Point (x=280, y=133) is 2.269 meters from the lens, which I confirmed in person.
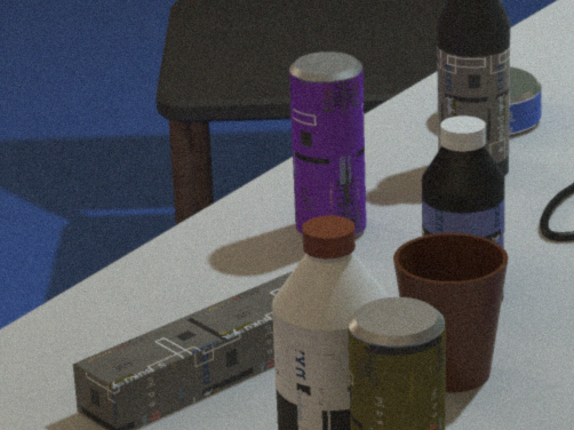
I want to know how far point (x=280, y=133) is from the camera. 2.269 meters
